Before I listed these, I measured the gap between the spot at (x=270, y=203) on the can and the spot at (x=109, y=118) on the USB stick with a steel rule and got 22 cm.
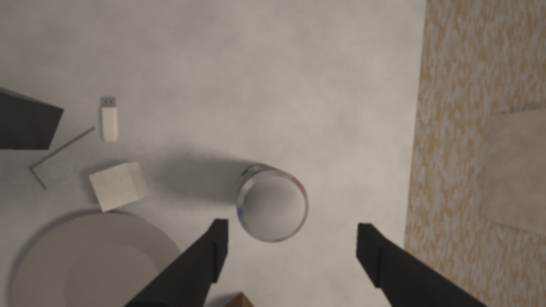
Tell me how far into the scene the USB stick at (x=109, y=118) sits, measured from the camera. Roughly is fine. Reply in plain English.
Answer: 29 cm from the camera.
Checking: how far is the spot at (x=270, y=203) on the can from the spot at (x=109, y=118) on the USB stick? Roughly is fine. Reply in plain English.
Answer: Straight line: 22 cm.
